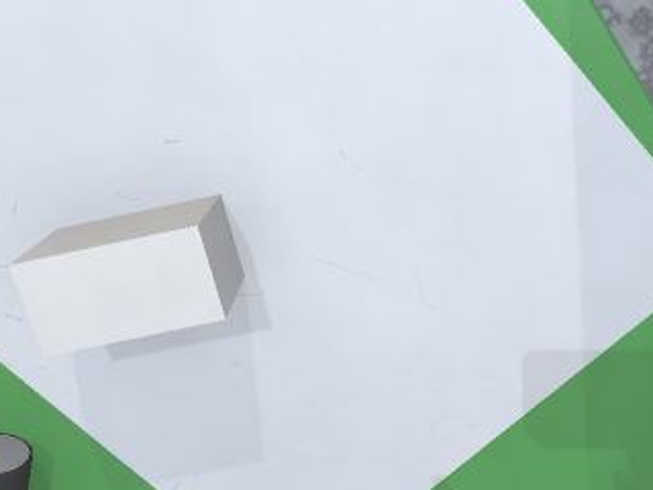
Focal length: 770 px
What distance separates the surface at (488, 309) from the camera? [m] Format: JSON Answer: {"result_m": 0.346}
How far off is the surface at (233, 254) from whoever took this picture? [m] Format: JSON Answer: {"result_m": 0.336}
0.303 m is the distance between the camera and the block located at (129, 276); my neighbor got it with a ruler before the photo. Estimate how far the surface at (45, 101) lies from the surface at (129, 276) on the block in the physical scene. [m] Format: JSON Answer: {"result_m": 0.088}
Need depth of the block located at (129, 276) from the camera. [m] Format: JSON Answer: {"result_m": 0.303}
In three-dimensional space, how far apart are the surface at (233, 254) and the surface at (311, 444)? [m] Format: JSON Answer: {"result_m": 0.105}
